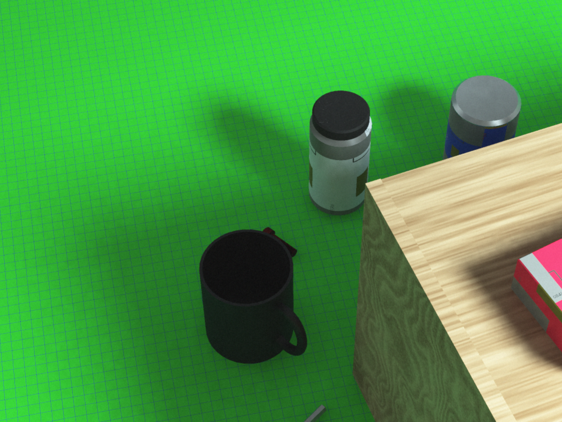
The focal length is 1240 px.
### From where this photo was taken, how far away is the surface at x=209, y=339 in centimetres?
126 centimetres

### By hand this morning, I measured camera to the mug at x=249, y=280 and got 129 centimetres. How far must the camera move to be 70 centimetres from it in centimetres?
59 centimetres

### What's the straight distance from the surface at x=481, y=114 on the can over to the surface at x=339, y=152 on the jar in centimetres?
16 centimetres

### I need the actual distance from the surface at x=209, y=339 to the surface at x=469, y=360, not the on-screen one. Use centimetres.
42 centimetres

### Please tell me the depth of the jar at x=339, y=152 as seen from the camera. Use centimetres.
127 centimetres

